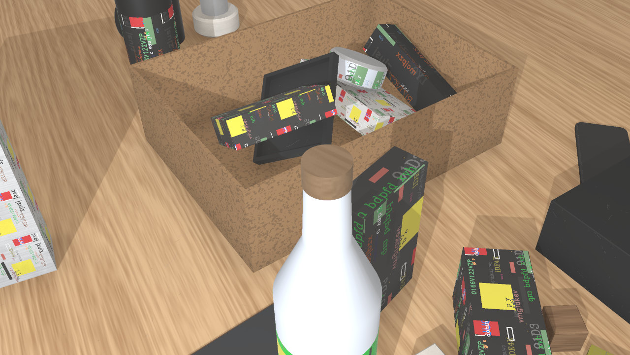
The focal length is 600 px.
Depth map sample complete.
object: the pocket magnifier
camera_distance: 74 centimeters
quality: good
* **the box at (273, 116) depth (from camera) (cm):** 65.7
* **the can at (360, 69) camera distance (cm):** 80.6
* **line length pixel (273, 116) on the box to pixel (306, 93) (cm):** 4.5
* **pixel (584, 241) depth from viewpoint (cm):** 62.1
